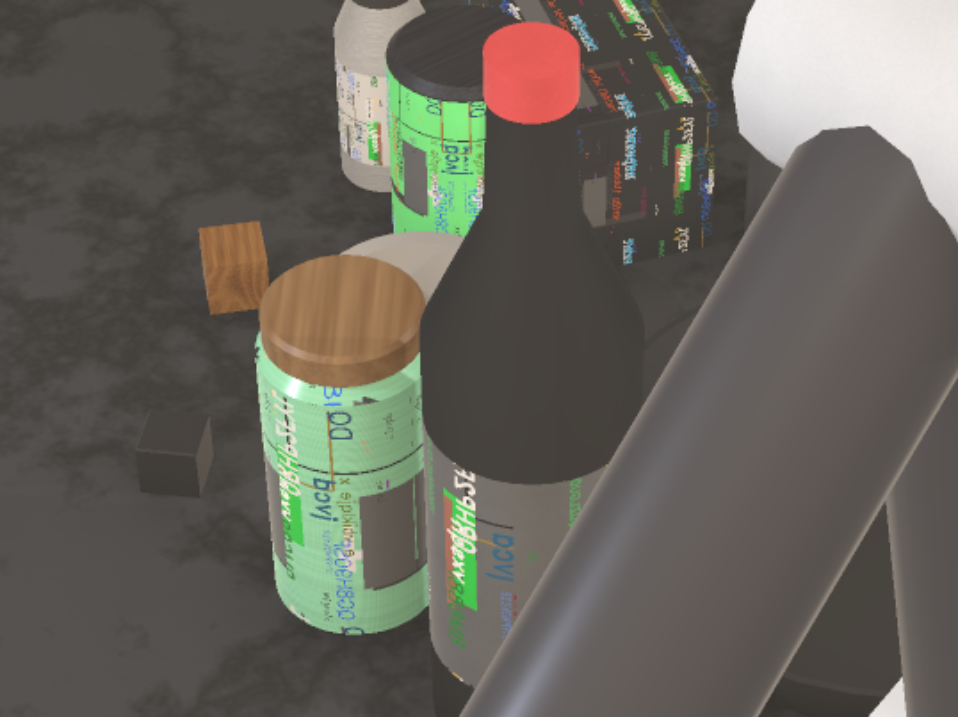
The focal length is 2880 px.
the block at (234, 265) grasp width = 27mm
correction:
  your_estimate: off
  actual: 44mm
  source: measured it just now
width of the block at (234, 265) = 44mm
